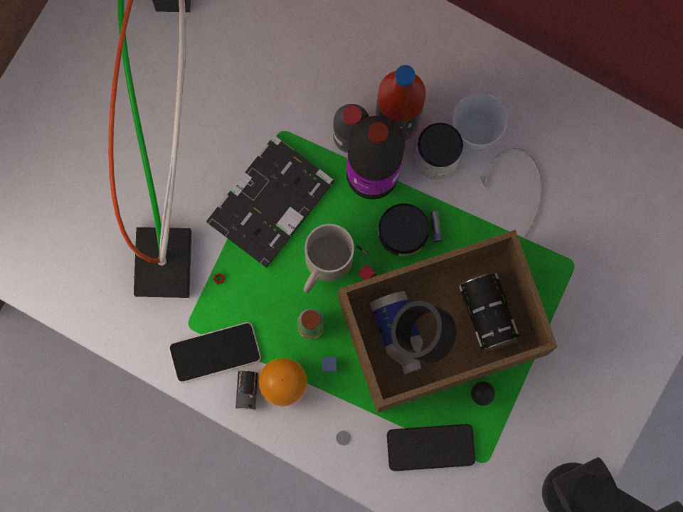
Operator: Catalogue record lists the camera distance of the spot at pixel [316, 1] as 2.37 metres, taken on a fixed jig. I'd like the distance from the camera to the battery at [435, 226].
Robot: 2.31 metres.
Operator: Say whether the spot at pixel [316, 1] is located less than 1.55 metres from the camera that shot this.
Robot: No.
